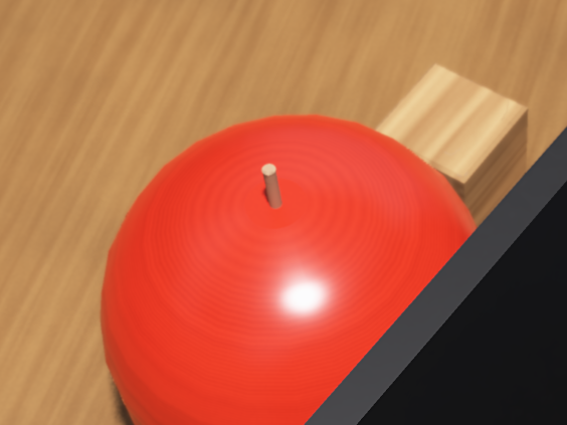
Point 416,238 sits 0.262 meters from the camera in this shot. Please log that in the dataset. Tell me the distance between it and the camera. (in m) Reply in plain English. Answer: Based on your figure, 0.262 m.
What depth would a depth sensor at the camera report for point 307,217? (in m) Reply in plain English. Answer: That's 0.259 m.
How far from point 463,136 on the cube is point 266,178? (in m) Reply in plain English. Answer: Straight line: 0.086 m.
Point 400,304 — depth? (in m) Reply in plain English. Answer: The depth is 0.257 m.
